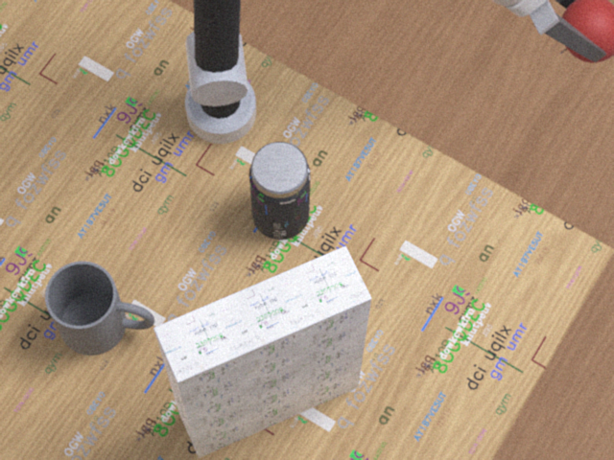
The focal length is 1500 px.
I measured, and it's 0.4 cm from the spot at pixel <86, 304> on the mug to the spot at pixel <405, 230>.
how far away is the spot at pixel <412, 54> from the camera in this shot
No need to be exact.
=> 2.5 m
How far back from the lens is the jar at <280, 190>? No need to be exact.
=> 1.5 m
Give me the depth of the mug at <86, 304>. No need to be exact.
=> 1.6 m
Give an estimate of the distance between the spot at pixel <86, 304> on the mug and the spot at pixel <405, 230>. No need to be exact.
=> Roughly 0.4 m. The 0.4 cm figure must have the wrong number or unit.
